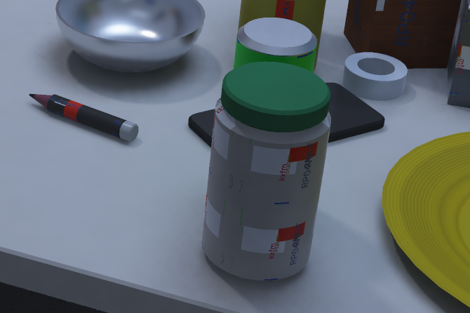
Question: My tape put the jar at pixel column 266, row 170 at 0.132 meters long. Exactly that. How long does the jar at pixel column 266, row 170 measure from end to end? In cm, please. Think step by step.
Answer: Real span = 13.2 cm (given)
No estimate is needed, so the answer is 13.2 cm.
